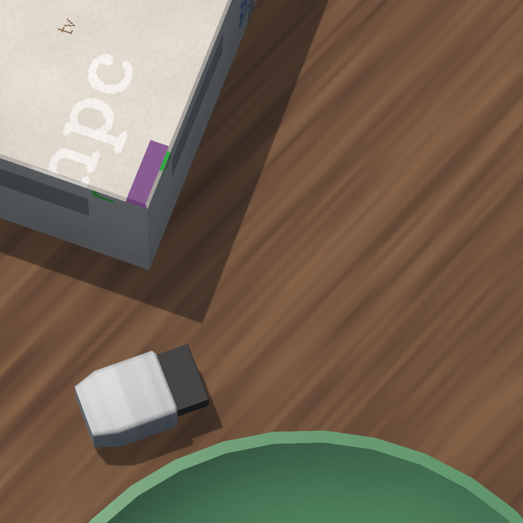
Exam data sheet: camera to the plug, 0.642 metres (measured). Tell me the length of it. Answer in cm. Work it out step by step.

Depth ≈ 64.2 cm (from the question)
Opposite edges: (83, 417), (199, 375)
Size in pixels = √((199 − 83)² + (417 − 375)²) = 123 px
Focal length ≈ 2580 px
Physical size = depth × size in pixels / focal length = 64.2 × 123 / 2580 = 3.1 cm
